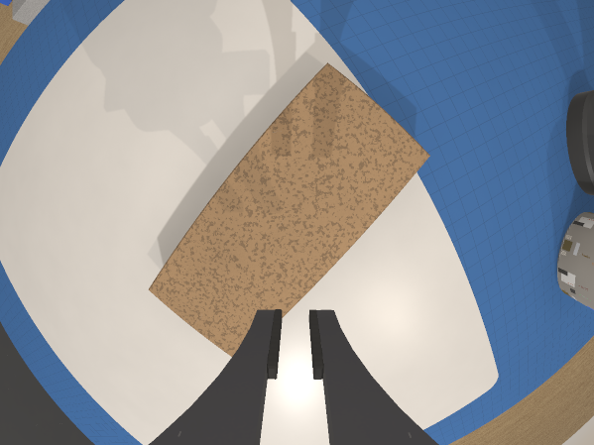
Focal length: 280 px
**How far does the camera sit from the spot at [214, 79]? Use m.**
0.139 m.

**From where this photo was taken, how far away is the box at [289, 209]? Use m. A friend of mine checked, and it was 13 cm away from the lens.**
Using the given value, 0.13 m.

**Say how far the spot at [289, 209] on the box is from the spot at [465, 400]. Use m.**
0.237 m

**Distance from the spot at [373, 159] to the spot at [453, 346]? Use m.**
It comes to 0.154 m.

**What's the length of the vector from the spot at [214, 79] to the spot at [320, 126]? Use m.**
0.074 m

